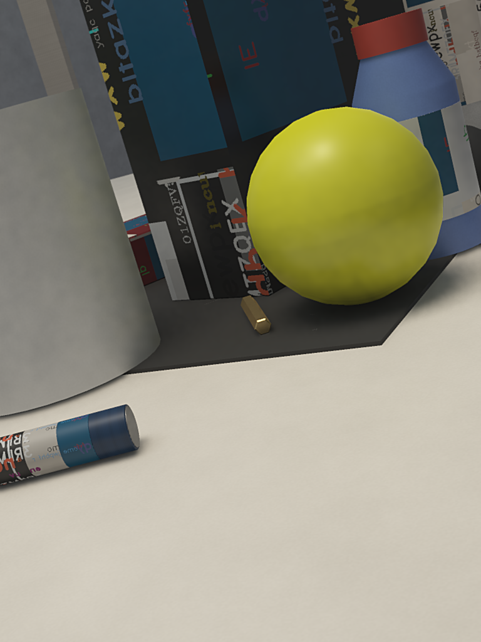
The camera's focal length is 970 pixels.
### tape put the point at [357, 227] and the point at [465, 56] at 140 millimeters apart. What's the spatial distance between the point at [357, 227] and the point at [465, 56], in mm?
I get 140 millimeters.

